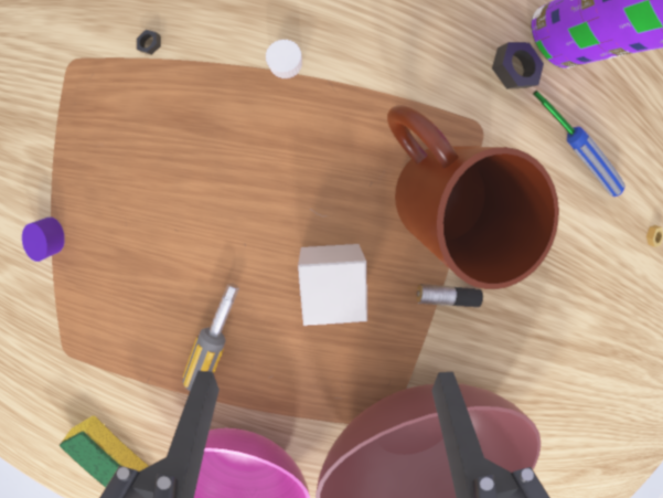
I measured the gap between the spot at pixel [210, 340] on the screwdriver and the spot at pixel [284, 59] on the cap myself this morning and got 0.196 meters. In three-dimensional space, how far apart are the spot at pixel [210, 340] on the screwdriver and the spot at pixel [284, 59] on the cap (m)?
0.196 meters
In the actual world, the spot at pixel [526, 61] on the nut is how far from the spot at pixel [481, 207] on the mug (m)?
0.116 meters
